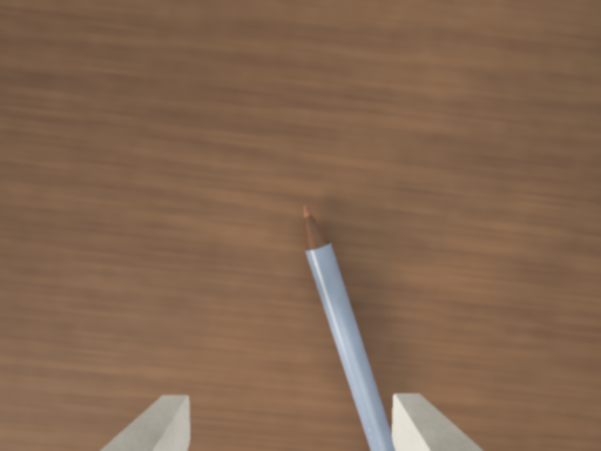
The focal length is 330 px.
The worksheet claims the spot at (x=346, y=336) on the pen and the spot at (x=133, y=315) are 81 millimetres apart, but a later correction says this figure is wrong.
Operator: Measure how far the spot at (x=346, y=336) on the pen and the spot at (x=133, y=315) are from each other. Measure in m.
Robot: 0.086 m
